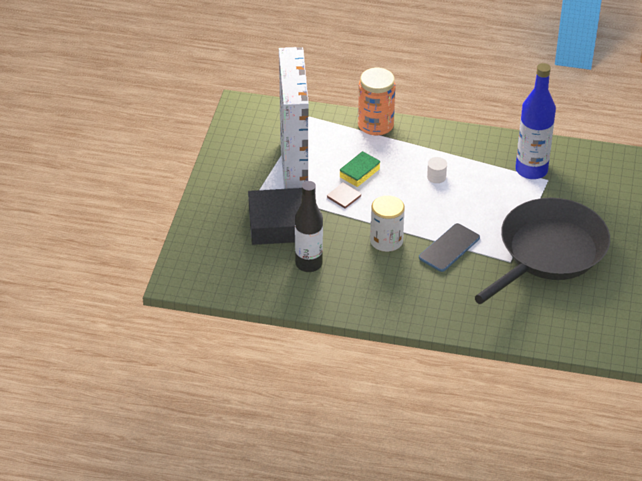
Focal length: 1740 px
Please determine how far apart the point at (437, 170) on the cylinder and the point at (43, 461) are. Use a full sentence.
The point at (437, 170) on the cylinder and the point at (43, 461) are 1.3 meters apart.
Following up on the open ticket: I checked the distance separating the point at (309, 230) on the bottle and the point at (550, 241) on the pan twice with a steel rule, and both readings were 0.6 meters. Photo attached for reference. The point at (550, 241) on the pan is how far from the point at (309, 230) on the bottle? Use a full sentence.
The Euclidean distance from the point at (309, 230) on the bottle to the point at (550, 241) on the pan measures 0.6 meters.
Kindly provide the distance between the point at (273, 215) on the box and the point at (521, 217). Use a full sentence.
As the crow flies, the point at (273, 215) on the box to the point at (521, 217) is 0.6 meters.
